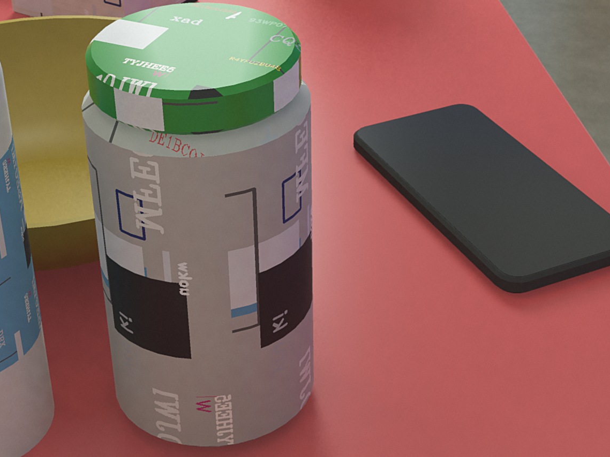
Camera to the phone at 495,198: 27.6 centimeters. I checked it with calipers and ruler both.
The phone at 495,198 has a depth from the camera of 27.6 centimeters.
